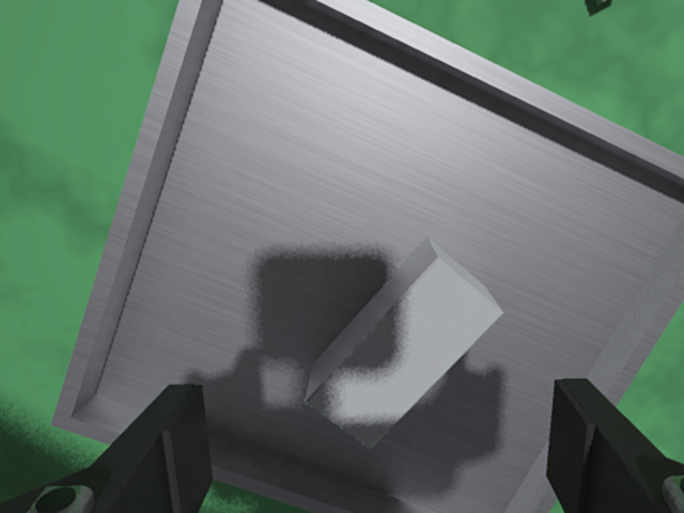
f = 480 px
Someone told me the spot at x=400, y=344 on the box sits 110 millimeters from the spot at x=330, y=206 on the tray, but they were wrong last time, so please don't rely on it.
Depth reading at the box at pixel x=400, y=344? about 162 millimeters
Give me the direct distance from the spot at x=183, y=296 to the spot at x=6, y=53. about 102 millimeters
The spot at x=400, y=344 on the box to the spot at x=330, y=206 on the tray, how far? about 57 millimeters
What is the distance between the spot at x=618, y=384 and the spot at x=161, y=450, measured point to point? about 165 millimeters
